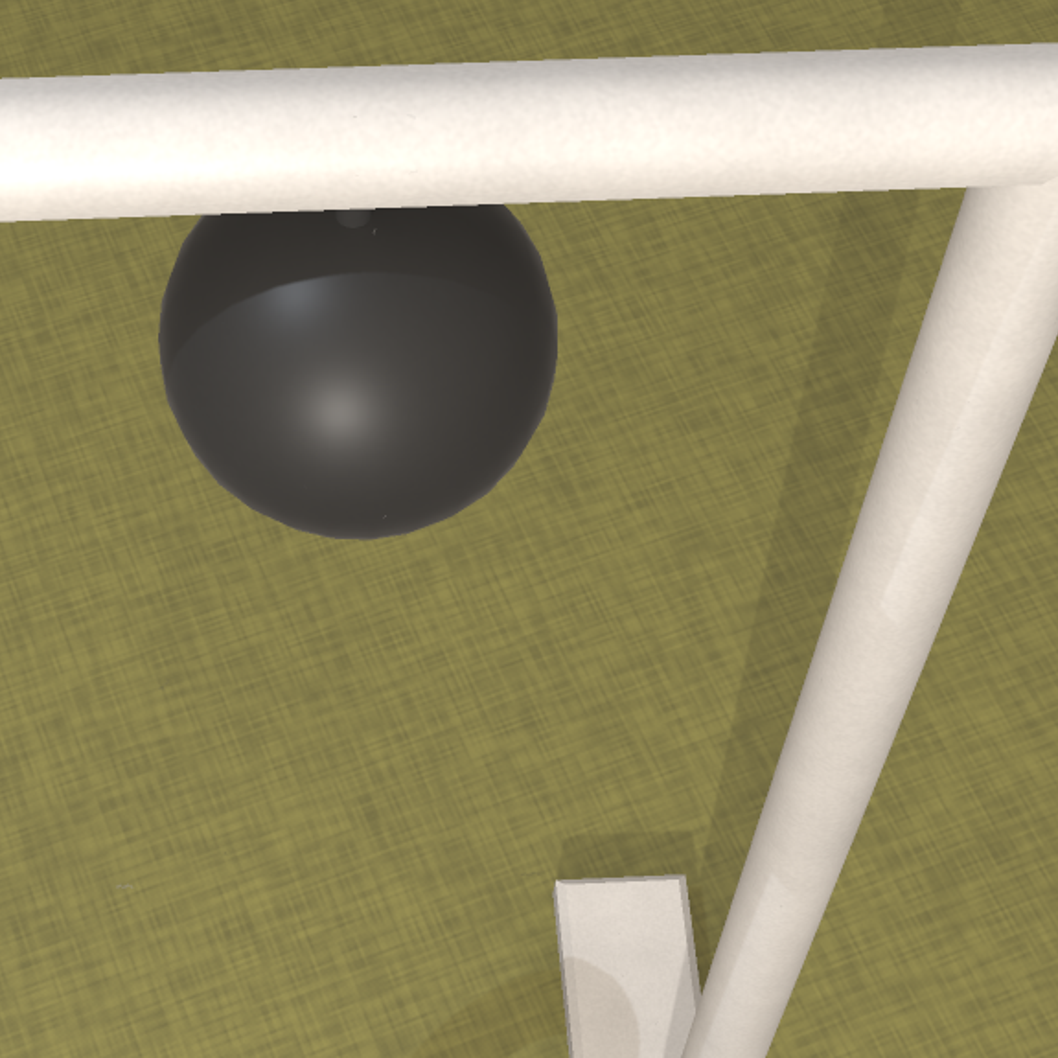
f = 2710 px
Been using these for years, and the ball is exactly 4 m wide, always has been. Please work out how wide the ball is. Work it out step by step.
4 m can't be right, so I'll go by the picture.
Distance: about 28.1 cm
Edges: (163, 380), (555, 366)
Size in pixels = sqrt((555 - 163)^2 + (380 - 366)^2) = 392 px
Actual size = distance * size in pixels / focal length = 28.1 * 392 / 2710 = 4.1 cm
